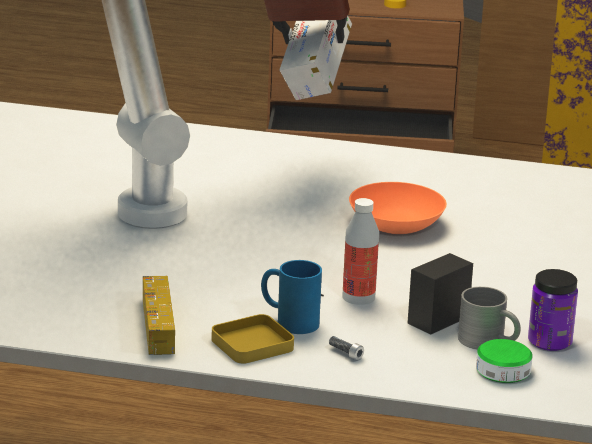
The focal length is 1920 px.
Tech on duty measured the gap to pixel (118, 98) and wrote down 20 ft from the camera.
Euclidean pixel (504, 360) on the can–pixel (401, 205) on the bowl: 2 ft.
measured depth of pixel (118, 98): 20 ft.
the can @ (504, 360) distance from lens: 9.4 ft.
